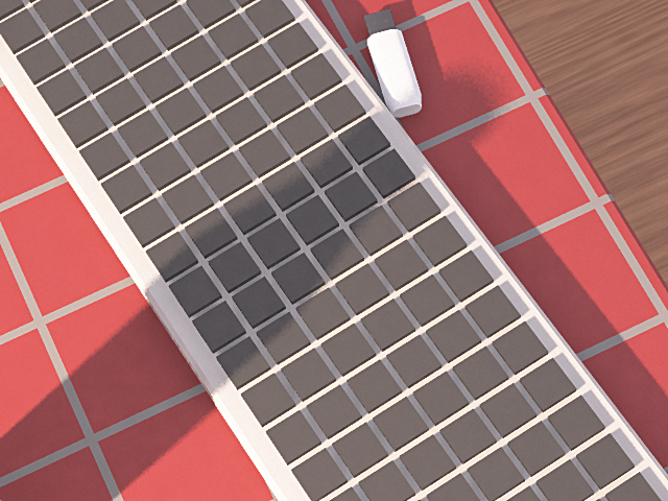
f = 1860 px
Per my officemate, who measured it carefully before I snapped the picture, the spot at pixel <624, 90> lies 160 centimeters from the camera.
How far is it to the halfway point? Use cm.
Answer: 80 centimeters
